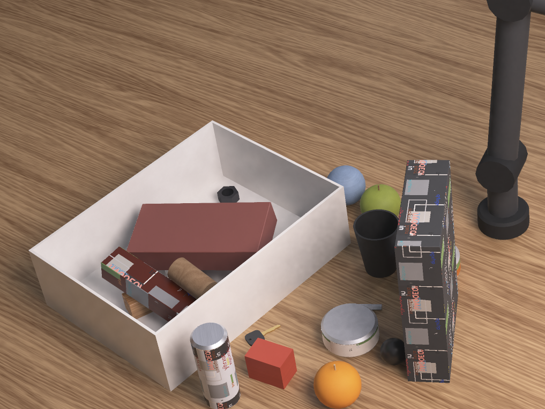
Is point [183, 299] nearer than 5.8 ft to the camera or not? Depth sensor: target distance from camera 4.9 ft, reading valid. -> Yes.
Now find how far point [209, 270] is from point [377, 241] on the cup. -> About 0.7 ft.
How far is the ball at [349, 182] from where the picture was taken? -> About 5.3 ft.
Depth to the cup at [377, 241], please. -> About 4.9 ft.
